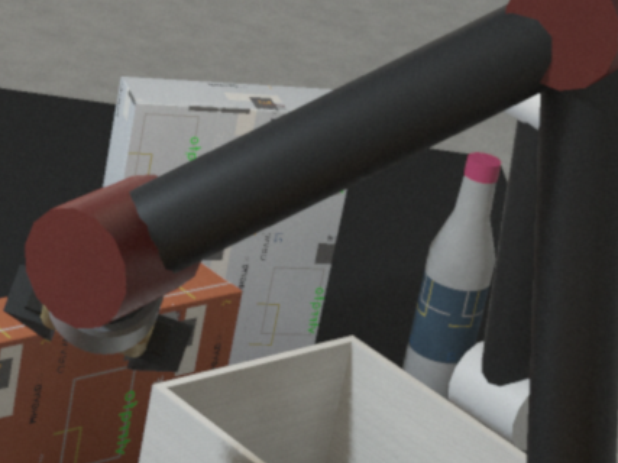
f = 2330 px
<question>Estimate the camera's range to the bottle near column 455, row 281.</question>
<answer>About 2.08m from the camera.</answer>
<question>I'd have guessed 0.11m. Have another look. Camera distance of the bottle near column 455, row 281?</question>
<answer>Somewhere near 2.08m.</answer>
